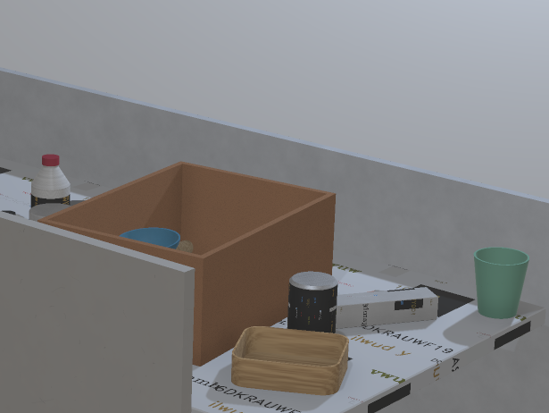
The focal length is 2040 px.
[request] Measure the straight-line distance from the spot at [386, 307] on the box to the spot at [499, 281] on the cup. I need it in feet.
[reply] 0.6 feet.
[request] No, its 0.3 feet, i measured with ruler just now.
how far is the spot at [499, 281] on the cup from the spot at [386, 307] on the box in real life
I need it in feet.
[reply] 0.3 feet.
